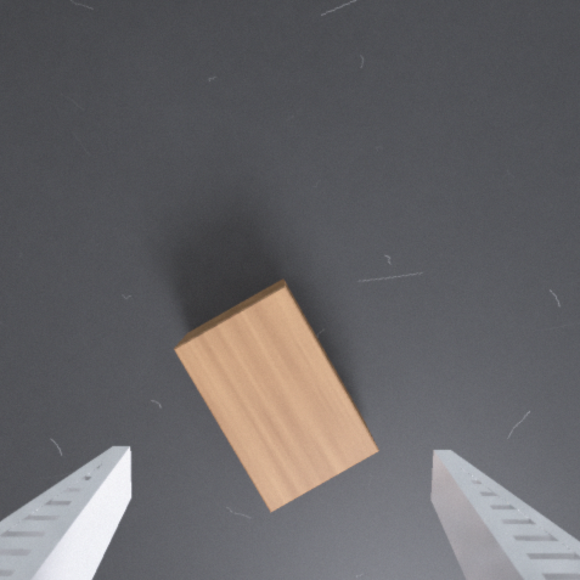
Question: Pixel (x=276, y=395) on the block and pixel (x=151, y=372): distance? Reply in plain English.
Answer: The distance is about 6 centimeters.

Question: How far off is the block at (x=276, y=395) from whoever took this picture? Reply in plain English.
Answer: That's 19 centimeters.

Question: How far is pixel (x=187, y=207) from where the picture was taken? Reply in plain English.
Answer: Estimated at 21 centimeters.

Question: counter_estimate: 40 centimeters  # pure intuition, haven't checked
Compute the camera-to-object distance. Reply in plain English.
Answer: The depth is 21 centimeters.

